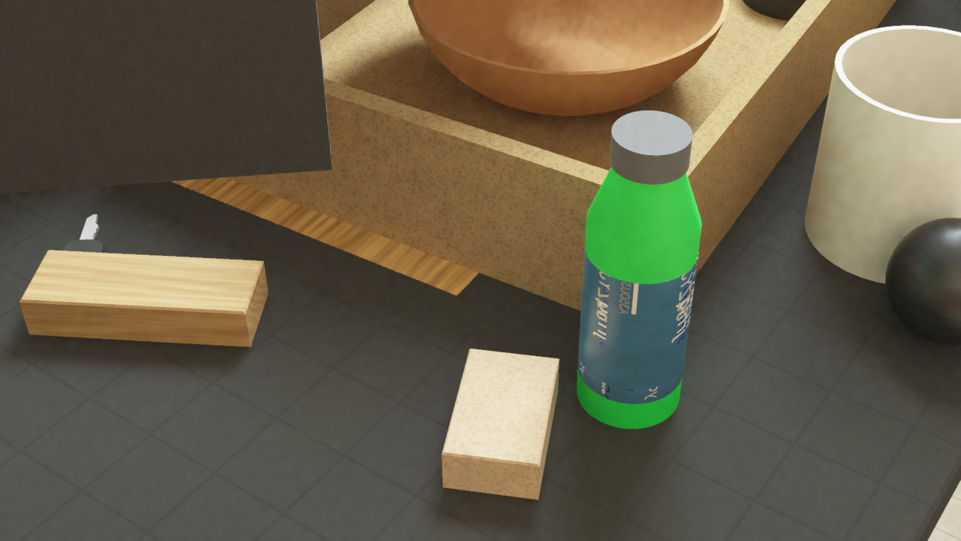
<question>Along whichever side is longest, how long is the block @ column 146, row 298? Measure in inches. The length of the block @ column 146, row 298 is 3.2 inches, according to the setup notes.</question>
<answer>3.2</answer>
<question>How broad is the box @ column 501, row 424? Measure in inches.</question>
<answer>1.2</answer>
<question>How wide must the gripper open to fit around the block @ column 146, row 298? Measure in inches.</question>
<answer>1.2</answer>
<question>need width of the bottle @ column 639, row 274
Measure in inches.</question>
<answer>1.3</answer>
